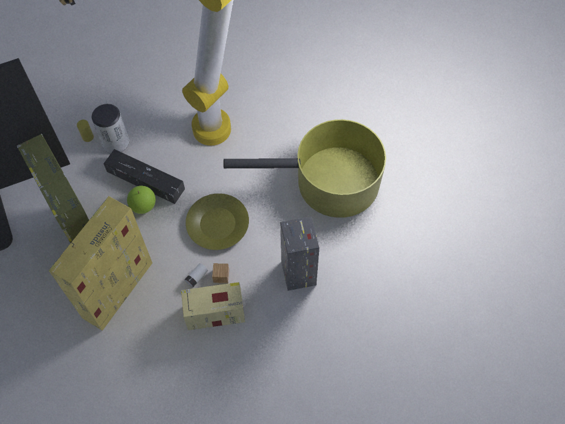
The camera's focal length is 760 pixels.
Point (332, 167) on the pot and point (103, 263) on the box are 0.6 metres apart.
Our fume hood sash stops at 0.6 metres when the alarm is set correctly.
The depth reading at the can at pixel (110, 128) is 1.8 metres.
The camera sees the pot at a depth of 1.8 metres.
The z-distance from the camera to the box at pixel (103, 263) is 1.5 metres.
